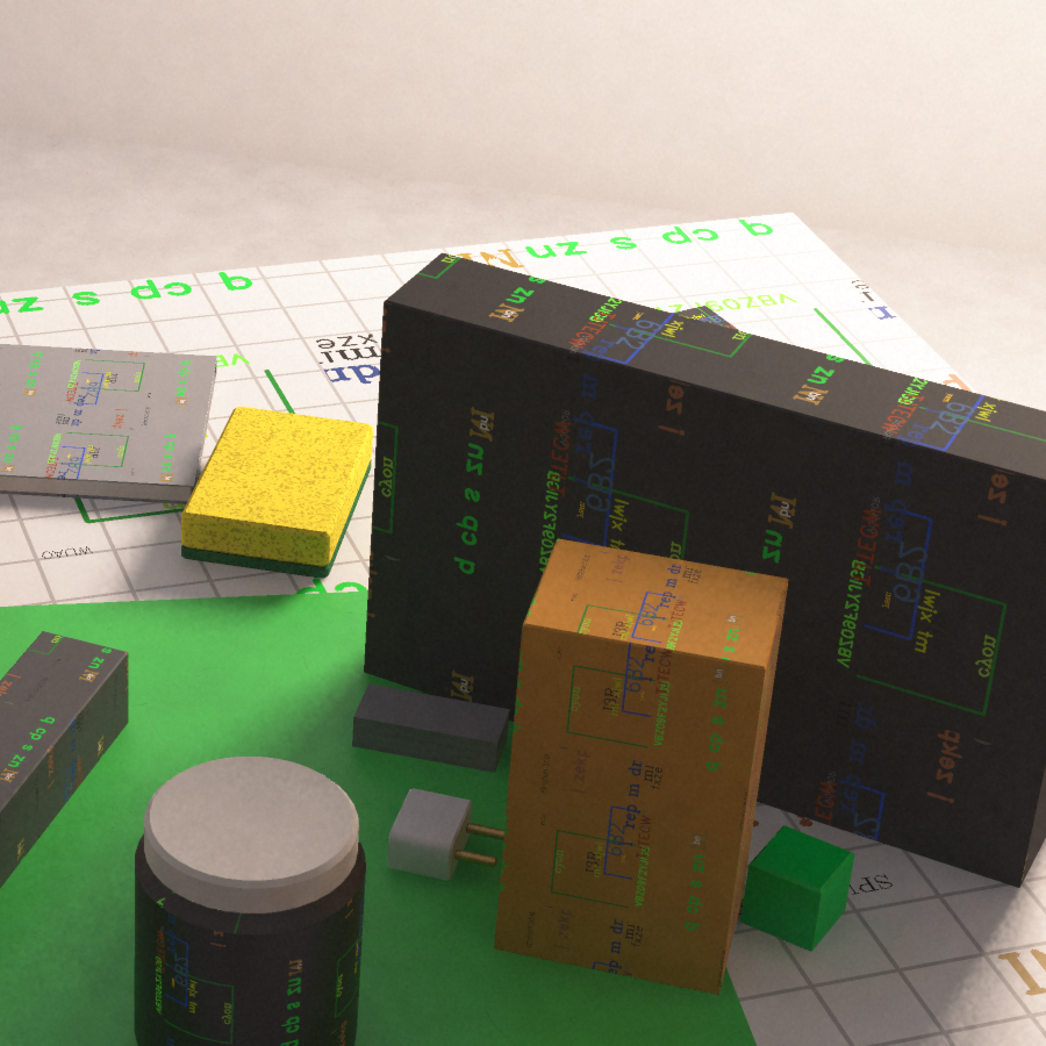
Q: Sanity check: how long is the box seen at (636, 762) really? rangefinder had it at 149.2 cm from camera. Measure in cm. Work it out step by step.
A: Distance ≈ 149.2 cm (from the question)
Endpoints: (602, 970), (662, 557)
Size in the image = √((662 − 602)² + (970 − 557)²) = 417 px
Focal length ≈ 2820 px
Real size = distance × size in the image ÷ focal length = 149.2 × 417 ÷ 2820 = 22.1 cm
